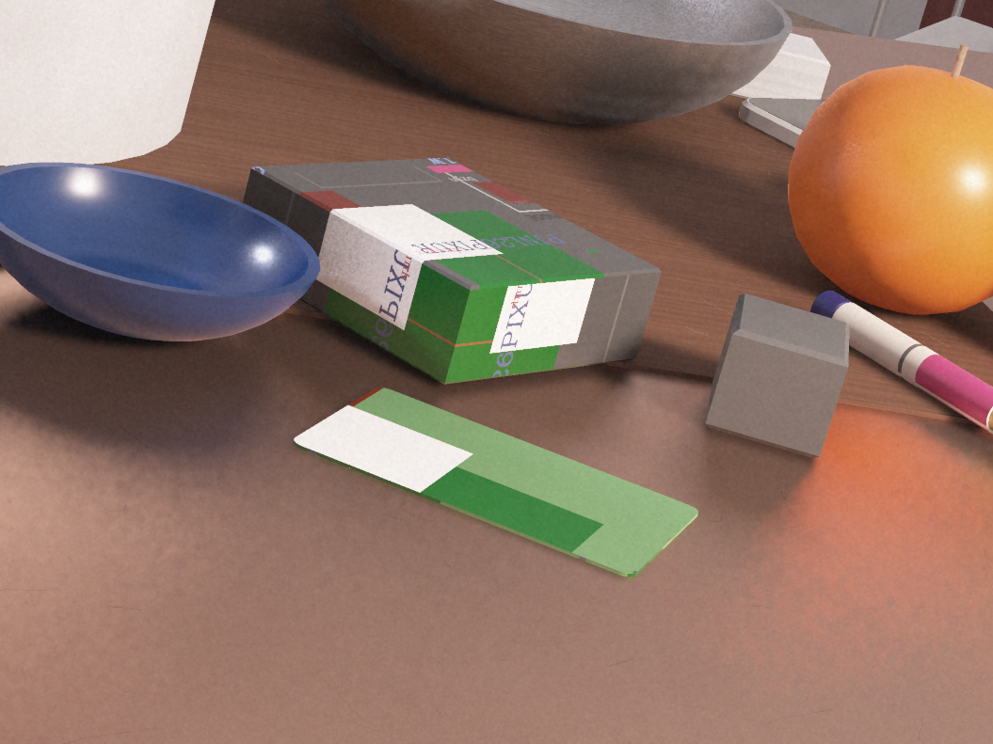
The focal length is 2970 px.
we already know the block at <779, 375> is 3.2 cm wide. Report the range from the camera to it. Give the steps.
Real size ≈ 3.2 cm, as given
Opposite edges: (719, 358), (838, 393)
Apparent size = √((838 − 719)² + (393 − 358)²) = 124 px
Distance = focal length × real size / apparent size = 2970 × 3.2 / 124 = 76.6 cm
